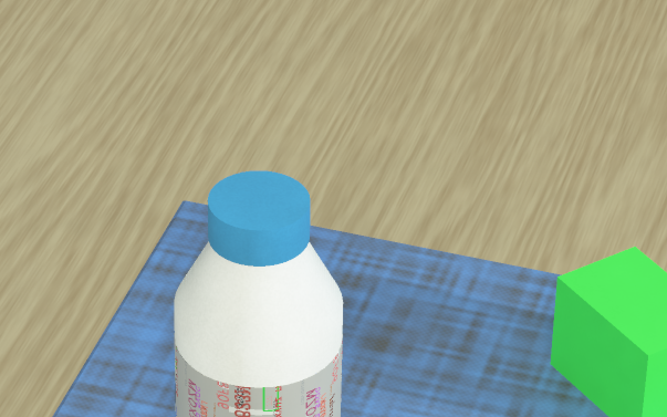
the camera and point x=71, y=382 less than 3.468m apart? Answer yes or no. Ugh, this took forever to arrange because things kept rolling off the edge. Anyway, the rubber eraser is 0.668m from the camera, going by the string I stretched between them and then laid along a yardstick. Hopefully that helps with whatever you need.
yes
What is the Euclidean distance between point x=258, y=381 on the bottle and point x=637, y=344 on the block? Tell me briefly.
Estimated: 0.145m.
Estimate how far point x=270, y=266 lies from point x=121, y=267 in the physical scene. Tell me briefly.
Looks like 1.617m.
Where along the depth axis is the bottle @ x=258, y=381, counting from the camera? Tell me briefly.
The depth is 0.876m.
